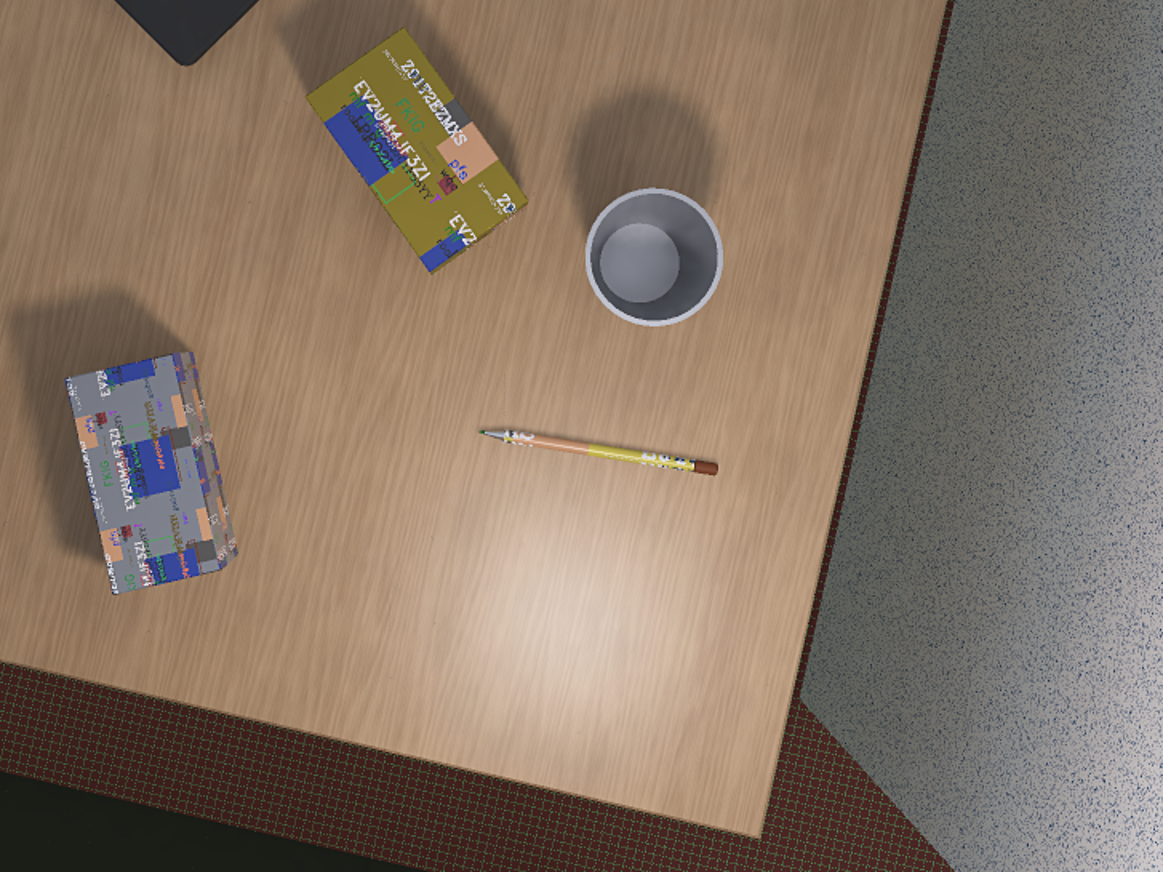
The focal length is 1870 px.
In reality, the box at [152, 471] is 7.9 cm wide.
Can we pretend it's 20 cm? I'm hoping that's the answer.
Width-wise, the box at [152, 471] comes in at 7.9 cm.
